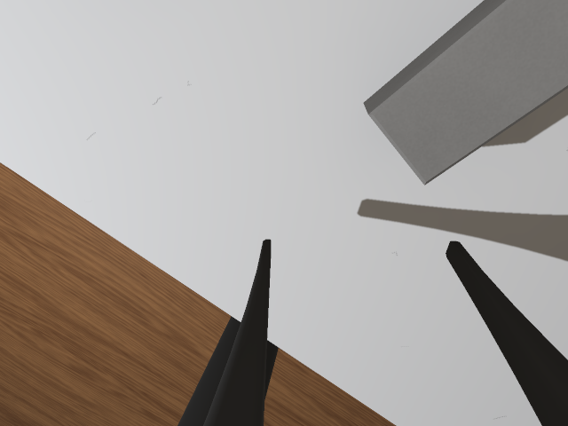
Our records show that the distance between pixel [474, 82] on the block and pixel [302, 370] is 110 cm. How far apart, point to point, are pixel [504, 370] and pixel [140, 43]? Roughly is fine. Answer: approximately 23 cm
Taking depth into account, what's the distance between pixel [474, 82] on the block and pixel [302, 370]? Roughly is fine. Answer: 110 cm
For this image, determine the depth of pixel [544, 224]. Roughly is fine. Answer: approximately 14 cm
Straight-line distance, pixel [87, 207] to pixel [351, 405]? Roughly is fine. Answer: approximately 113 cm
